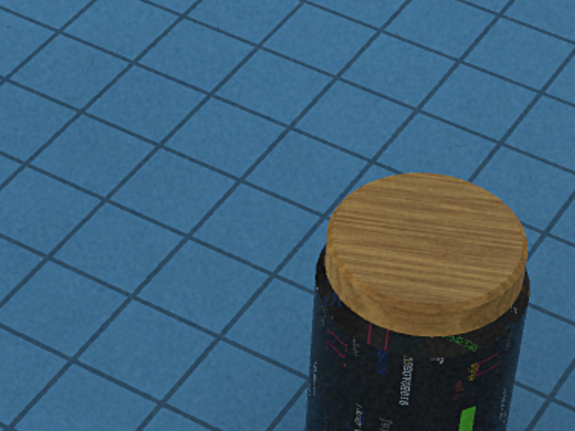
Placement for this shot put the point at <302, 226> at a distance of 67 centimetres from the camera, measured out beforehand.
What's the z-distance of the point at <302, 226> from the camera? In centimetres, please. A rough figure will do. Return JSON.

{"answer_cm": 67}

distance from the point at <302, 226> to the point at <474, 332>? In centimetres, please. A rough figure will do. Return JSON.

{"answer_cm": 15}

